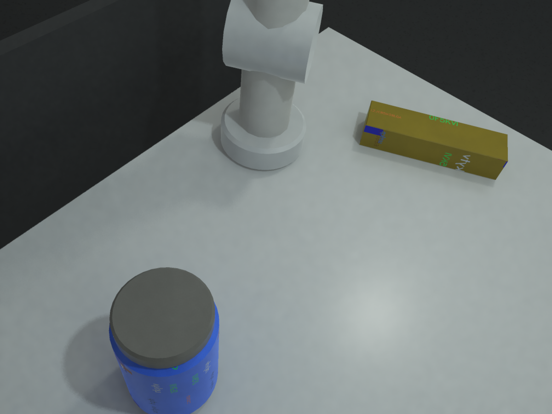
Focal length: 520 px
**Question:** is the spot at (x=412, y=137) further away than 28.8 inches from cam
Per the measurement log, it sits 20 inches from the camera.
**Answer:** no

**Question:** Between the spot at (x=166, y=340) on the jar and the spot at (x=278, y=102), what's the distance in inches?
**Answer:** about 9.6 inches

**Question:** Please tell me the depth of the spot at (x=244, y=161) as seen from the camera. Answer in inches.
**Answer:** about 19.3 inches

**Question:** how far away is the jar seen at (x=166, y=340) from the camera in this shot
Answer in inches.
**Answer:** about 11.1 inches

